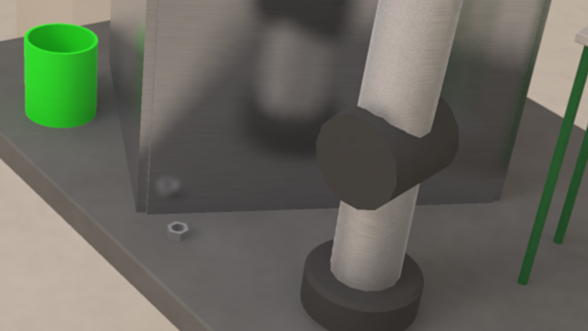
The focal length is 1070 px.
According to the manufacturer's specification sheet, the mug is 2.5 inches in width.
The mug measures 2.5 inches across.
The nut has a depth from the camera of 35.2 inches.
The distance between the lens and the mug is 38.8 inches.
